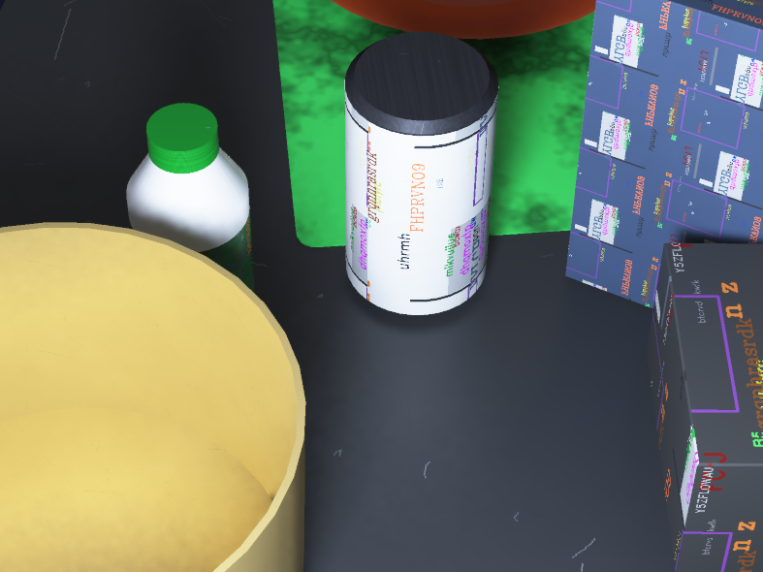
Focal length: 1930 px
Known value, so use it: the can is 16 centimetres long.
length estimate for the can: 16 centimetres
